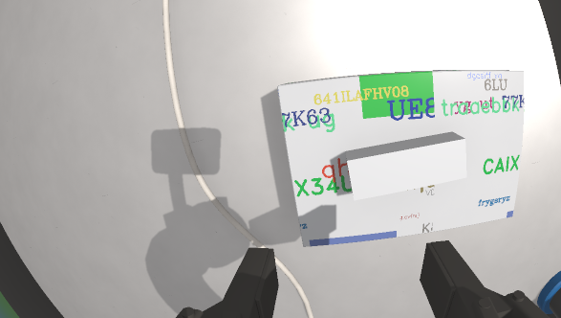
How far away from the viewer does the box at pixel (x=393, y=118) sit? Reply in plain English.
0.194 m or so.
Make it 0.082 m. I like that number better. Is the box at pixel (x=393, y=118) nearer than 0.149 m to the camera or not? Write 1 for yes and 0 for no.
0
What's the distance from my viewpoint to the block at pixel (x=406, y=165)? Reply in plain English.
Roughly 0.18 m.
